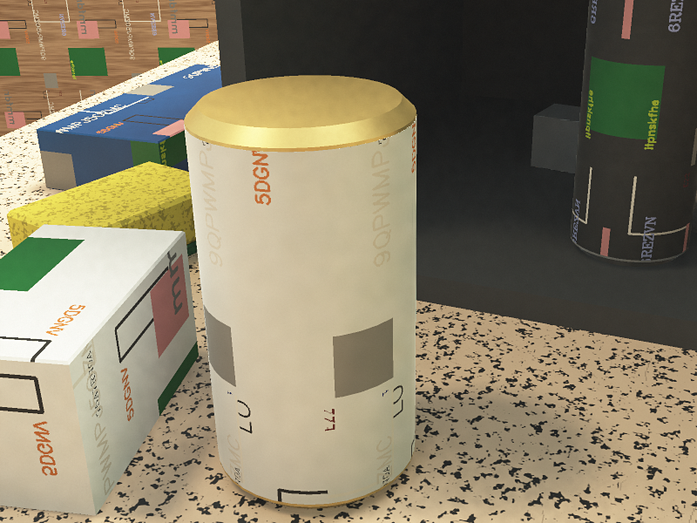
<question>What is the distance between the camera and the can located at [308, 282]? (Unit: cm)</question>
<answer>24.6 cm, roughly.</answer>
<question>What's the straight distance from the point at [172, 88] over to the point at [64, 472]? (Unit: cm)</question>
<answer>The distance is about 39.4 cm.</answer>
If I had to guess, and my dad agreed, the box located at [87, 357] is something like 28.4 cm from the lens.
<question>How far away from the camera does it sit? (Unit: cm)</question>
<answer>27 cm or so.</answer>
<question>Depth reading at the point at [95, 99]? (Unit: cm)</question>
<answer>It's 75.3 cm away.</answer>
